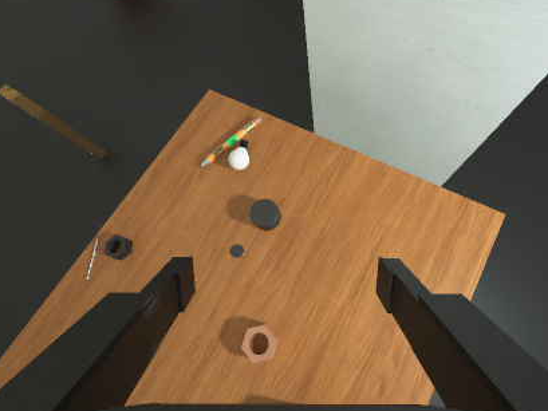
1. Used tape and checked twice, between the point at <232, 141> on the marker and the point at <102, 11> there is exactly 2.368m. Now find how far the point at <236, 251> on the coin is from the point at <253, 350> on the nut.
0.128m
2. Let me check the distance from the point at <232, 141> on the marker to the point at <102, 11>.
2.368m
